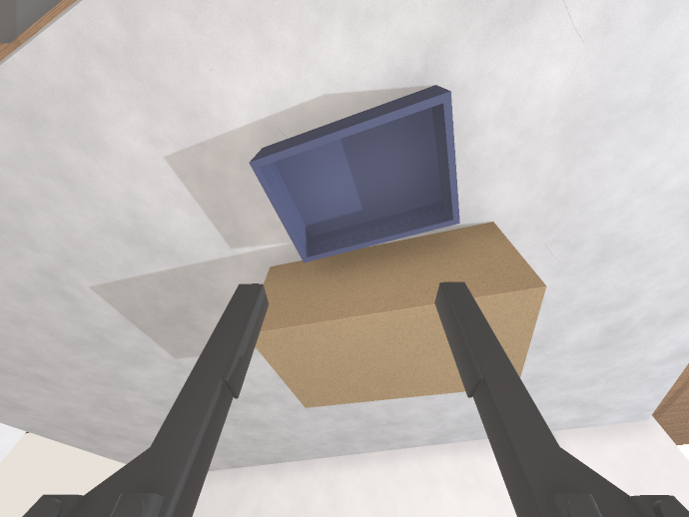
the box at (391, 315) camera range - 21 centimeters
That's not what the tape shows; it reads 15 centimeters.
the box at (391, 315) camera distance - 15 centimeters
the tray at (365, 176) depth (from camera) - 17 centimeters
